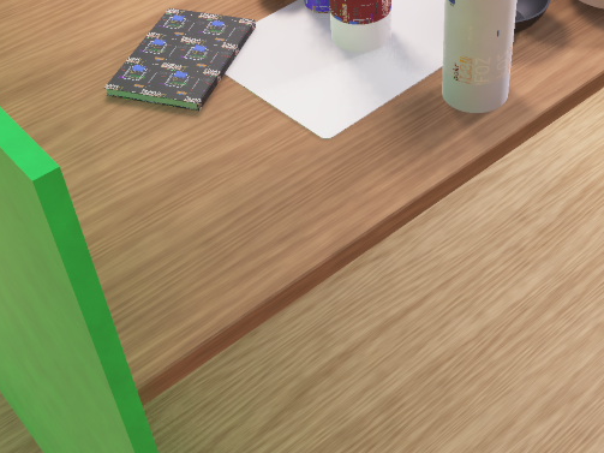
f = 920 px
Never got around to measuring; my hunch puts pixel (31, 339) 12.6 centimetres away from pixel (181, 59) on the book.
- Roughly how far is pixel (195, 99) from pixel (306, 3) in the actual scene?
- 23.2 centimetres
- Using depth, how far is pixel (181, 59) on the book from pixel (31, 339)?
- 37.2 centimetres
